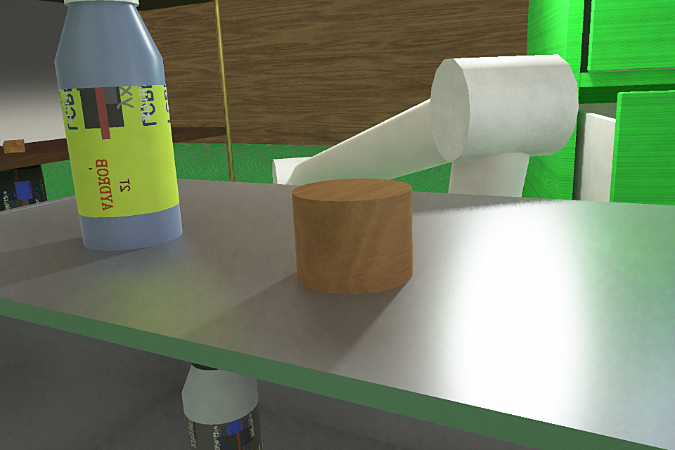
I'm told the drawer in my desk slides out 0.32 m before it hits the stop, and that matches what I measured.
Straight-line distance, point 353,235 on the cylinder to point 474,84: 0.21 m.
